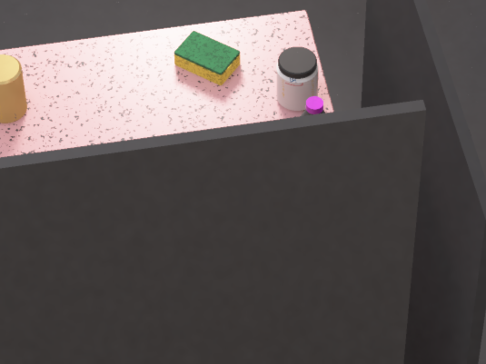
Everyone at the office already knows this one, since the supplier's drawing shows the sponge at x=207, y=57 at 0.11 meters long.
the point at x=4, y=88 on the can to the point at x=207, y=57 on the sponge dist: 0.38 meters
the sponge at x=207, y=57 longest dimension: 0.11 meters
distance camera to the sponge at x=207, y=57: 3.45 meters
